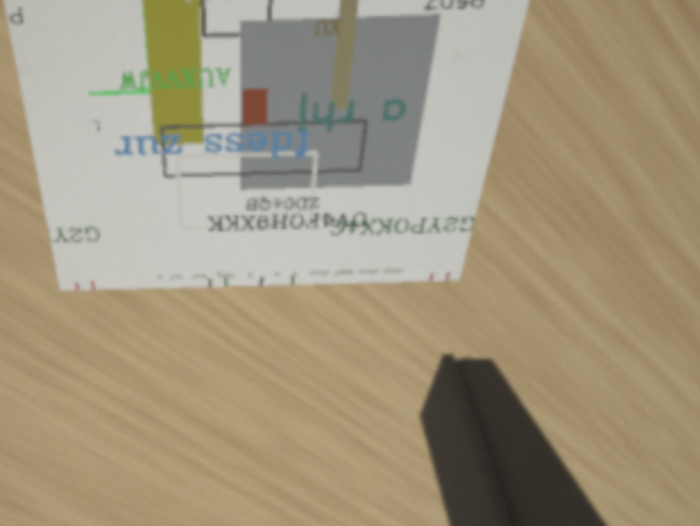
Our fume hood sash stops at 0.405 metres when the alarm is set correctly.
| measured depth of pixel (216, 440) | 0.44 metres |
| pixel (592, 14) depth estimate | 0.315 metres |
